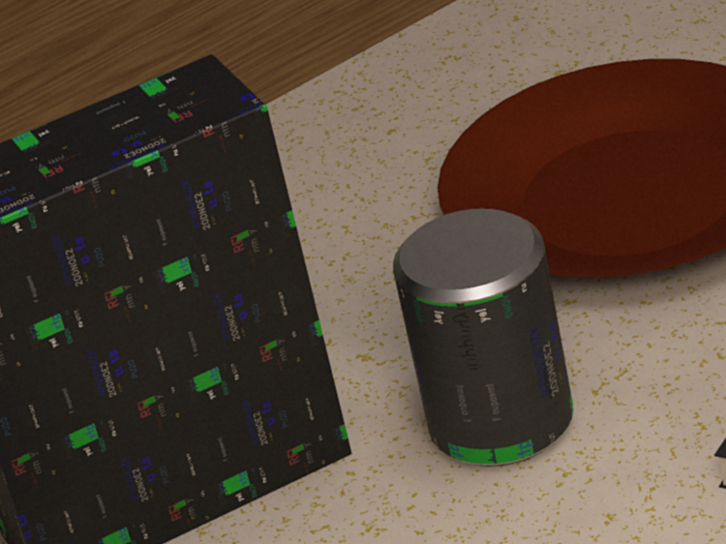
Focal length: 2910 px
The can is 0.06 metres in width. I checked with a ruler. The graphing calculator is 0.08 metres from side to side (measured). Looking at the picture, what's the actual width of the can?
The span of the can from edge to edge is 0.06 metres.
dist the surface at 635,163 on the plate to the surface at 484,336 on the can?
From the surface at 635,163 on the plate to the surface at 484,336 on the can it is 0.23 metres.
